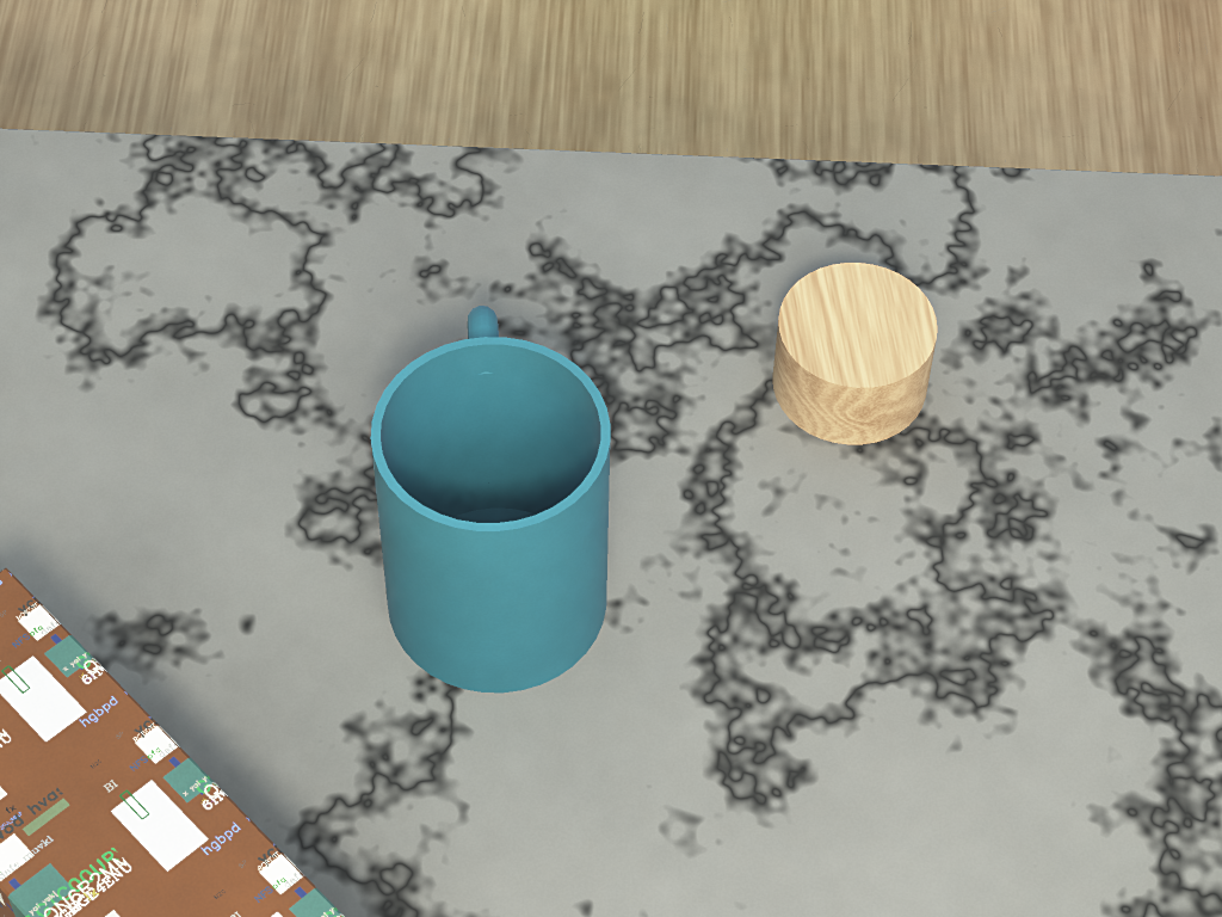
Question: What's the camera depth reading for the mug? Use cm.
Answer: 91.6

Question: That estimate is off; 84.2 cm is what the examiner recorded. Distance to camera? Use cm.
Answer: 84.2

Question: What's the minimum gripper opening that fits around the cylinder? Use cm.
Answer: 5

